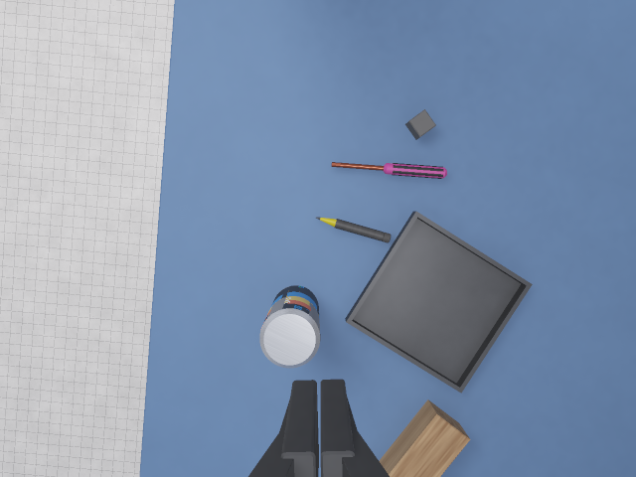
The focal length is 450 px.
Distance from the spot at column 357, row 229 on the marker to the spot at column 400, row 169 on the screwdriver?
around 8.2cm
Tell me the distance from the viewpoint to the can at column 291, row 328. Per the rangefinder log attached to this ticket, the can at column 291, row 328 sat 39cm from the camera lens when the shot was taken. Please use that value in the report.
39cm
